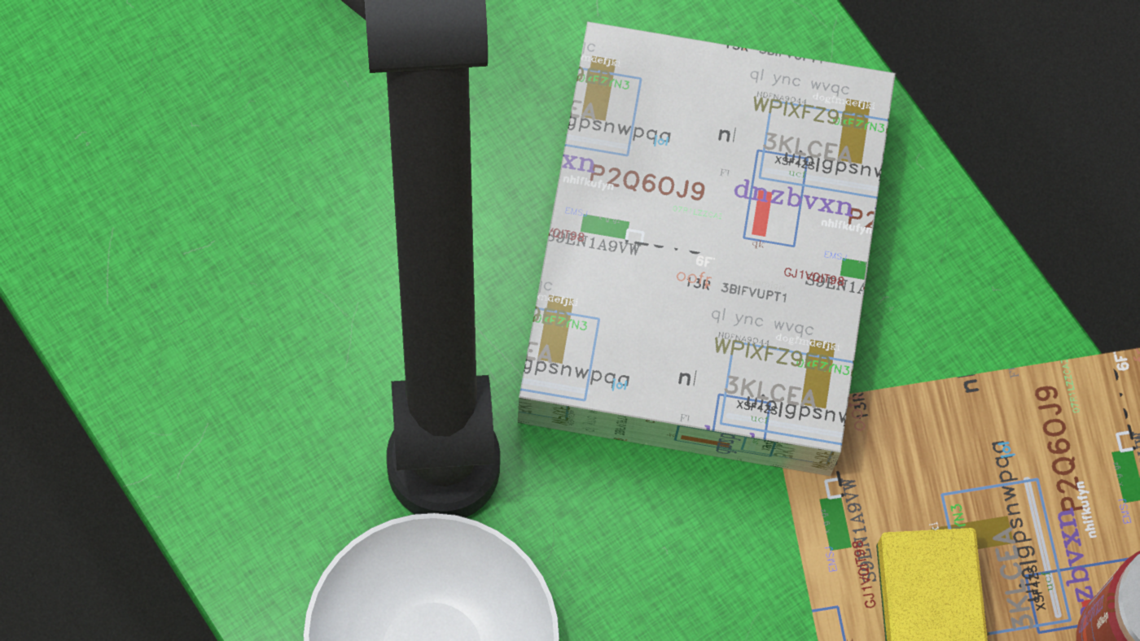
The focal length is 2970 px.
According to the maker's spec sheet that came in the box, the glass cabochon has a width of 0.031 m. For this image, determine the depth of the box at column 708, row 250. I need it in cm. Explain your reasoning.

Physical size ≈ 20.5 cm
Edges: (551, 222), (865, 275)
Apparent size = sqrt((865 - 551)^2 + (275 - 222)^2) = 318 px
Depth = focal length * physical size / apparent size = 2970 * 20.5 / 318 = 191.5 cm
